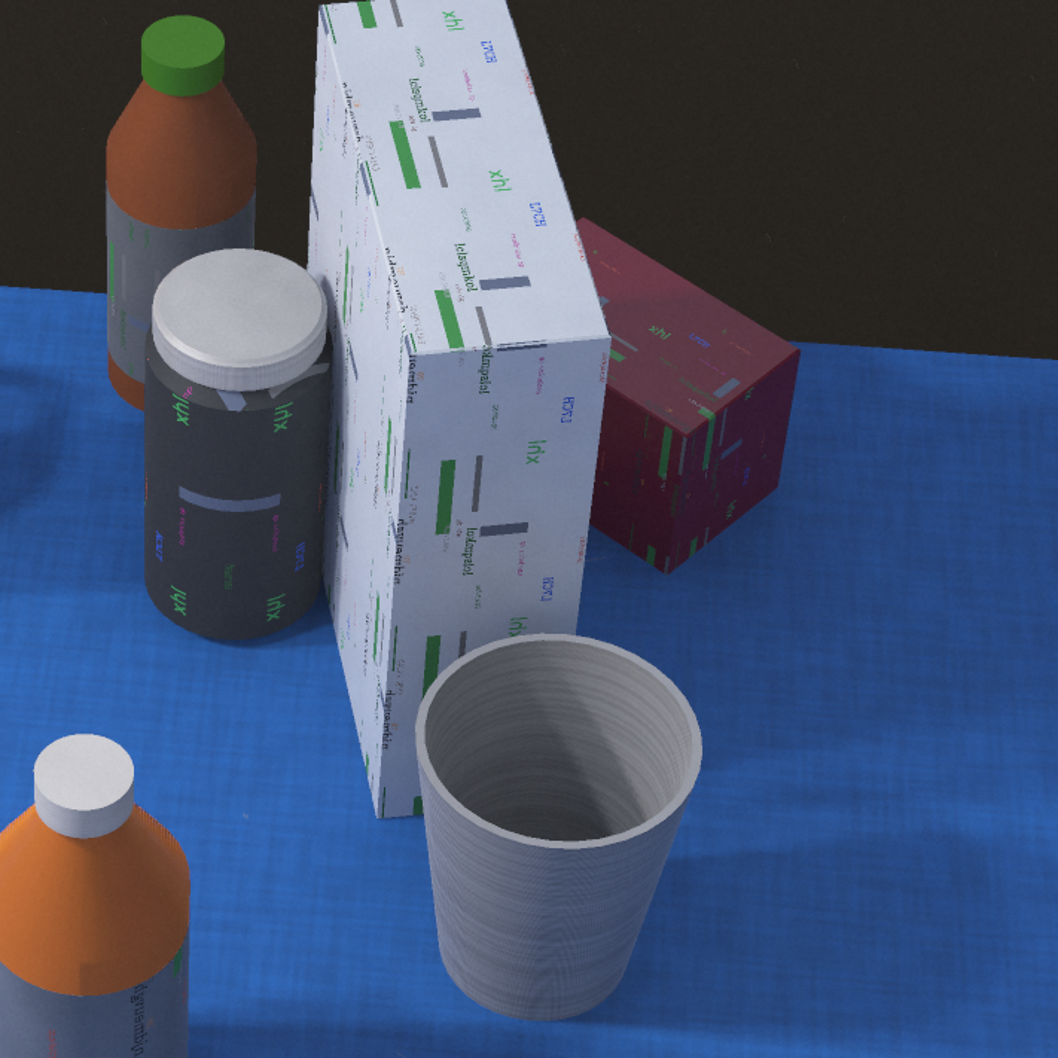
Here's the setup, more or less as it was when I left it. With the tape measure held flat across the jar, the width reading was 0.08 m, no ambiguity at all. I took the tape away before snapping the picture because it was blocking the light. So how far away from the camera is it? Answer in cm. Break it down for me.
Actual span = 8.0 cm (as stated)
Endpoints: (145, 444), (328, 444)
Span in the image = 328 - 145 = 183 px
Focal length: about 3950 px
Distance from the camera = focal length * actual span / span in the image = 3950 * 8.0 / 183 = 172.7 cm
